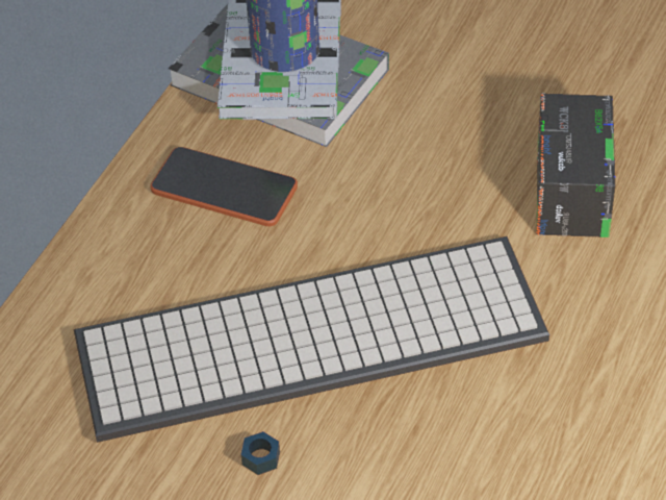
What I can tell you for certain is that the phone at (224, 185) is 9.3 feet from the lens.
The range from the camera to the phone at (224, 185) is 9.3 feet.
